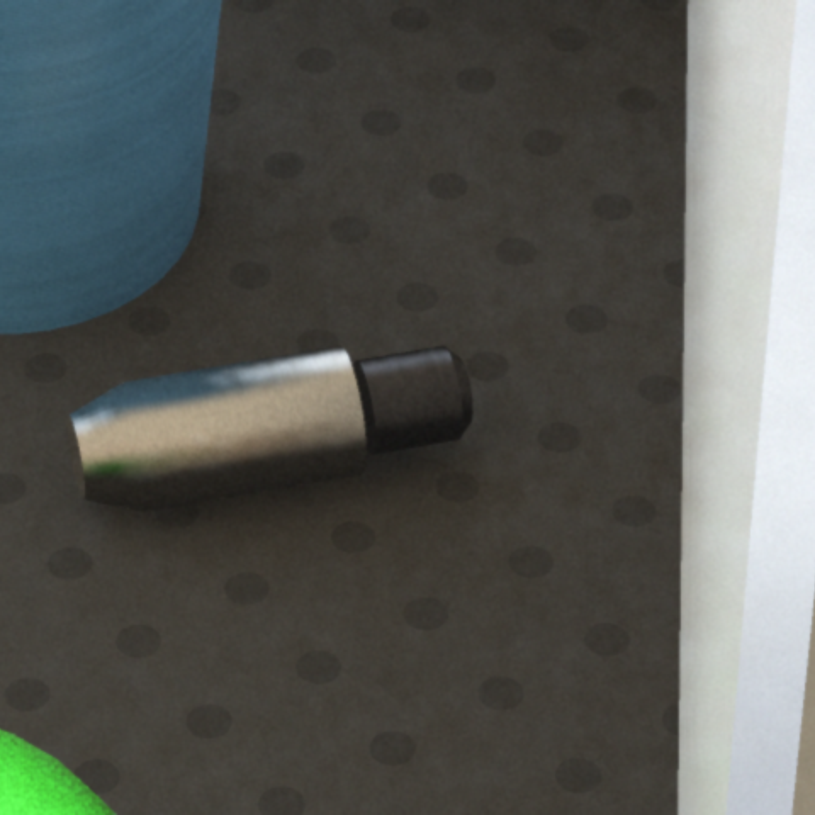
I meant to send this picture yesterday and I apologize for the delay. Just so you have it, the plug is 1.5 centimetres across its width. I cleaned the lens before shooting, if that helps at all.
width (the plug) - 1.5 centimetres
